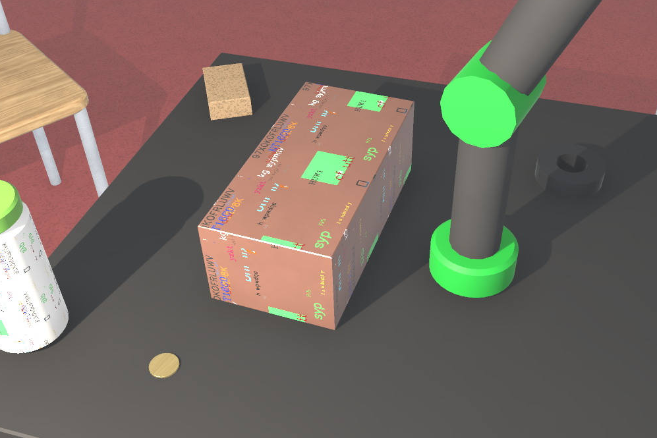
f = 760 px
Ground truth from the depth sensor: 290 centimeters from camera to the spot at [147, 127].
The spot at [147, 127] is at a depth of 290 centimeters.
